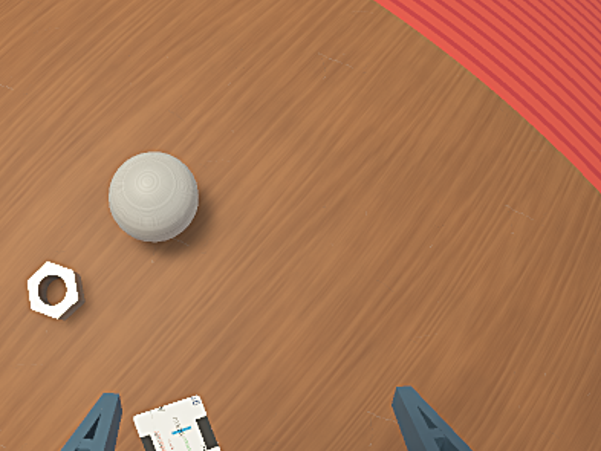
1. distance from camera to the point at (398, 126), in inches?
16.8
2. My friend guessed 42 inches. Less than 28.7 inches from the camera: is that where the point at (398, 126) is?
Yes
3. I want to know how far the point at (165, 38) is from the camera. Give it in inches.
16.2
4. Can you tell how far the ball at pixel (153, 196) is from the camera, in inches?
12
